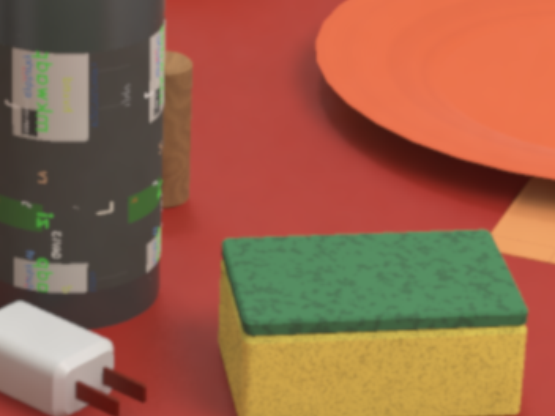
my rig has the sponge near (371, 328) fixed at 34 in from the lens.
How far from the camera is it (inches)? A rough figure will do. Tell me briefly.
Based on your figure, 34 in.

